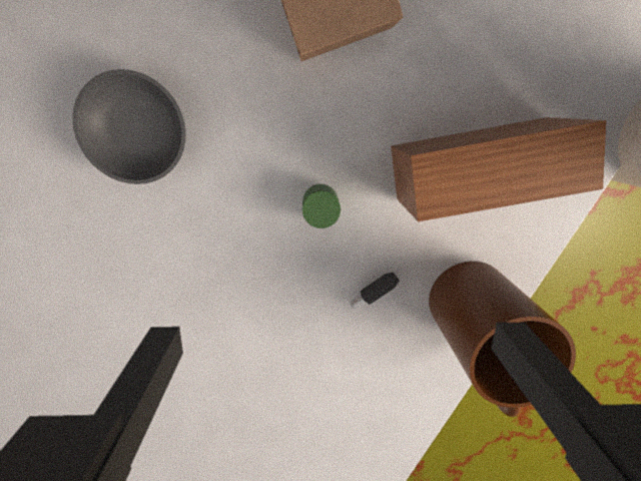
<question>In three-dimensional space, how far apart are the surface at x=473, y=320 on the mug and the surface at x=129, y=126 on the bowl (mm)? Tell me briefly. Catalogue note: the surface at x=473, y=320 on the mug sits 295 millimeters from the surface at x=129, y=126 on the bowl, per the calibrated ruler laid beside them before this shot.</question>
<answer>295 millimeters</answer>
